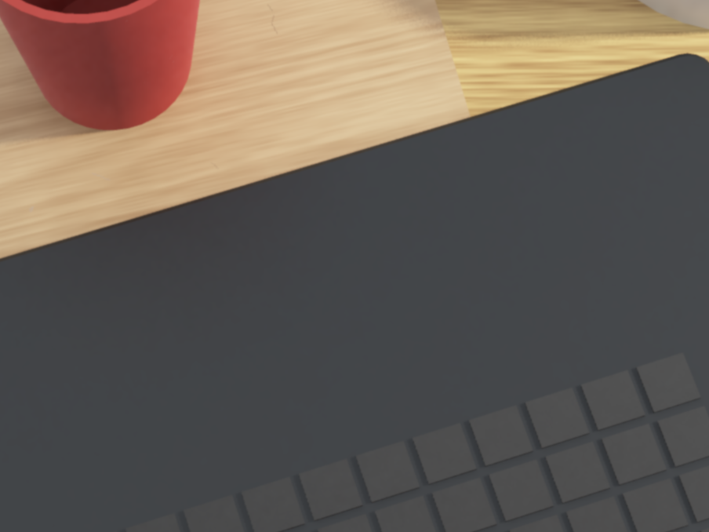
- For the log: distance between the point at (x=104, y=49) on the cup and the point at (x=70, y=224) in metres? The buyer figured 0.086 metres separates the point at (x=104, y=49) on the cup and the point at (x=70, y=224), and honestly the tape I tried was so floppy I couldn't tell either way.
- 0.085 metres
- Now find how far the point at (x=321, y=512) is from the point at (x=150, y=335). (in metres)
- 0.081 metres
